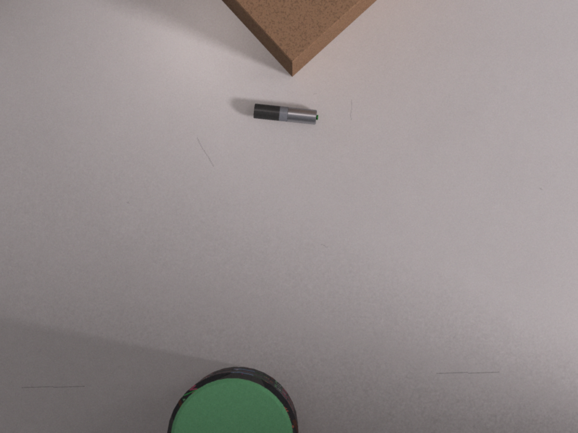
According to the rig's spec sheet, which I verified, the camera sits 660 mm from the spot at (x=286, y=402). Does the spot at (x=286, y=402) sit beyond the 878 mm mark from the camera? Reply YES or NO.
NO

